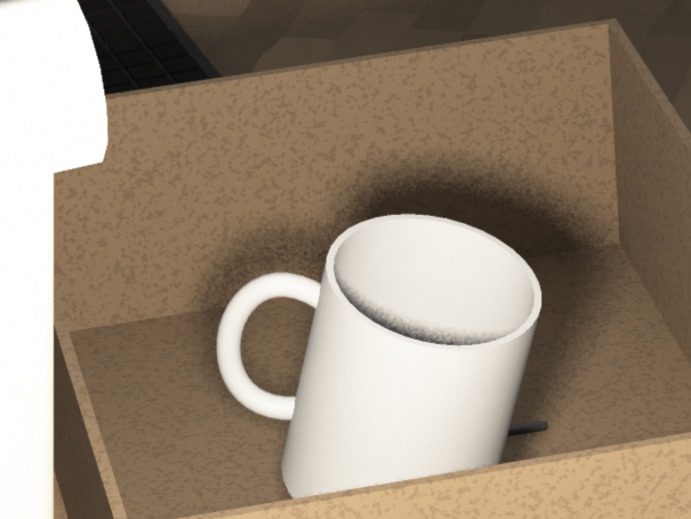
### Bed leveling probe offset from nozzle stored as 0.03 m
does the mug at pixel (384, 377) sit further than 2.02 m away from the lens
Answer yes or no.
No.

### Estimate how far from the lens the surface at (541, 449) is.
1.96 m.

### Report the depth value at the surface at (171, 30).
2.37 m.

